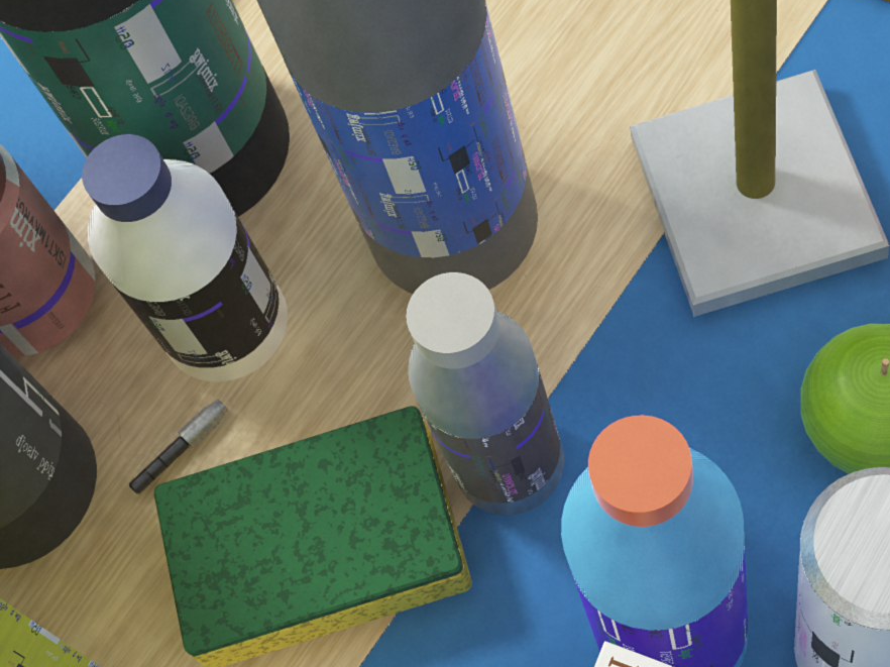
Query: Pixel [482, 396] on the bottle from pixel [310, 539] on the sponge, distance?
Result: About 11.7 centimetres.
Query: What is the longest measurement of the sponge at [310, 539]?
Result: About 11.4 centimetres.
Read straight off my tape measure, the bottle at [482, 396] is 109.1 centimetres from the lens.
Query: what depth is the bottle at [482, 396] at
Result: 109.1 centimetres.
